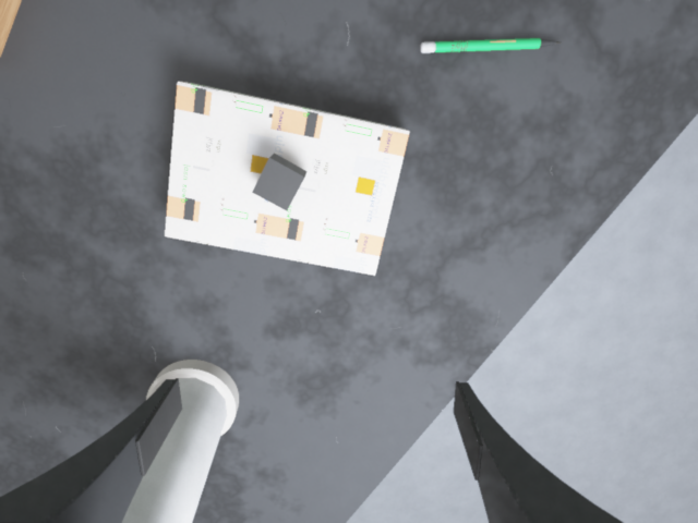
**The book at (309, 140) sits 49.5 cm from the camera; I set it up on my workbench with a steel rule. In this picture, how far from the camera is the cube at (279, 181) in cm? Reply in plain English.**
Depth: 46.9 cm.

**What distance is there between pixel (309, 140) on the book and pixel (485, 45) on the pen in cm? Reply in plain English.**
It comes to 21.5 cm.

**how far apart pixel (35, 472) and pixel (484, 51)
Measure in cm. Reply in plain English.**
83 cm

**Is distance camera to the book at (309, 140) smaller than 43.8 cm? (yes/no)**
no

